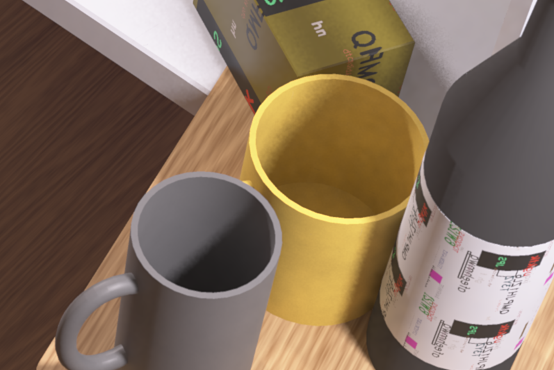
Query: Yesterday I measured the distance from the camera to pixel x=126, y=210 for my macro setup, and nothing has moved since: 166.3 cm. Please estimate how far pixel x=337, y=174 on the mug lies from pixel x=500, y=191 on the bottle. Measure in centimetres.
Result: Around 18.3 cm
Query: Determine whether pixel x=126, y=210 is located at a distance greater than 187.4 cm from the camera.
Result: No
